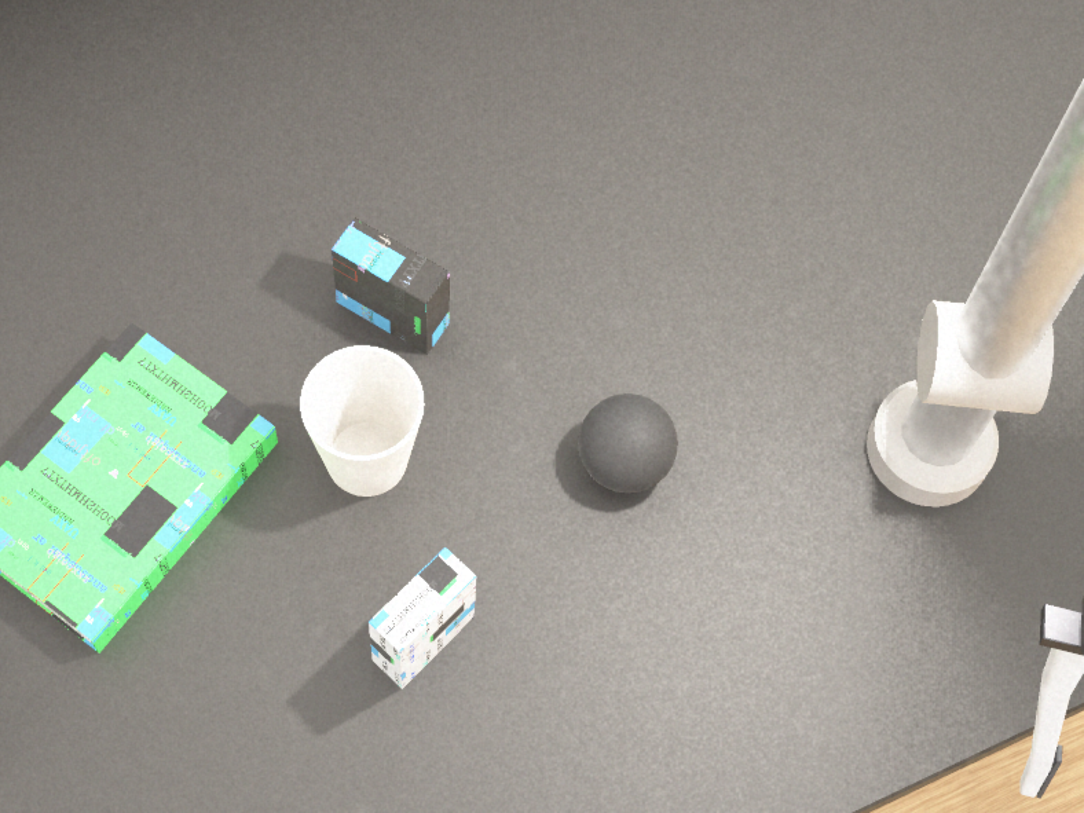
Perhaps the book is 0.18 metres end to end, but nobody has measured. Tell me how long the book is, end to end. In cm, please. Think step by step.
Depth ≈ 136.4 cm
Opposite edges: (22, 590), (204, 375)
Span in the image = √((204 − 22)² + (590 − 375)²) = 282 px
Focal length ≈ 2020 px
Real span = depth × span in the image / focal length = 136.4 × 282 / 2020 = 19.0 cm
